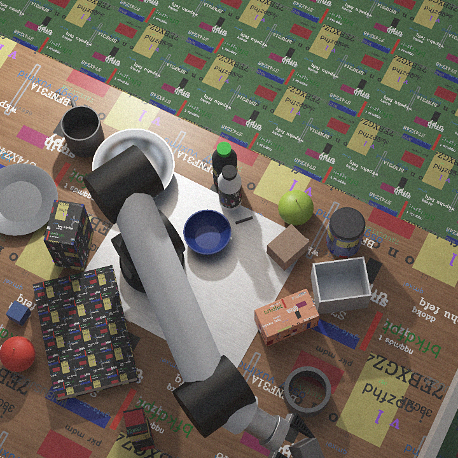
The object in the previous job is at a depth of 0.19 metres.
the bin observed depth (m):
2.3
